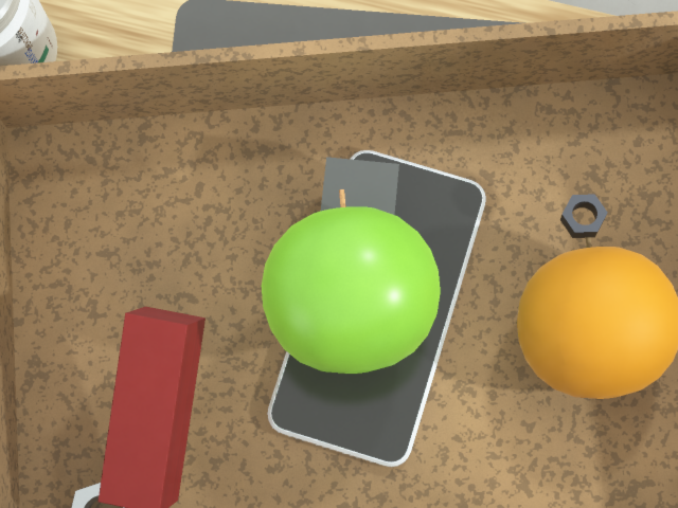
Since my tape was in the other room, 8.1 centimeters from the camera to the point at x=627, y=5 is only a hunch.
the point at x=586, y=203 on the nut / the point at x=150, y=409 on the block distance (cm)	23.4
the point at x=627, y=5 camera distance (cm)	172.9
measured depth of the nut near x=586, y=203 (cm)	70.1
